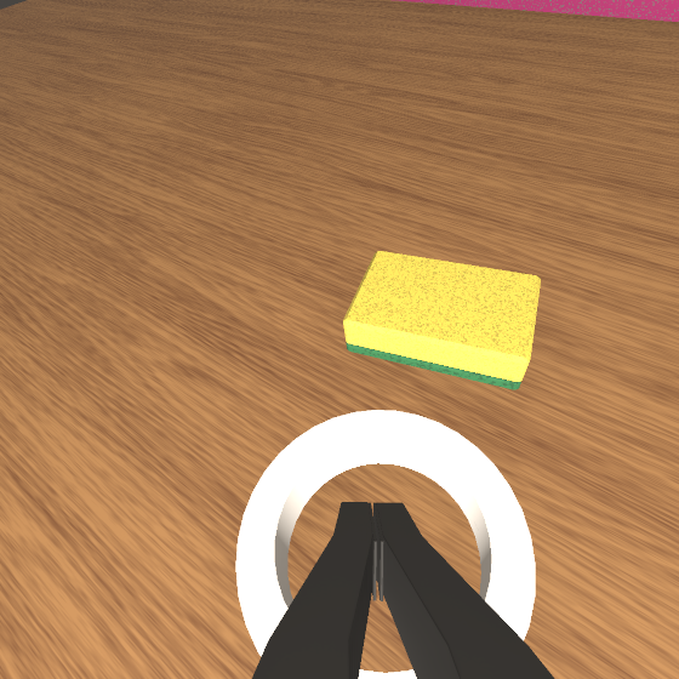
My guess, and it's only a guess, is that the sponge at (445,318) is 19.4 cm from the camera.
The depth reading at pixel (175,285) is 28.8 cm.
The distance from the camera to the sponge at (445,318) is 21.4 cm.
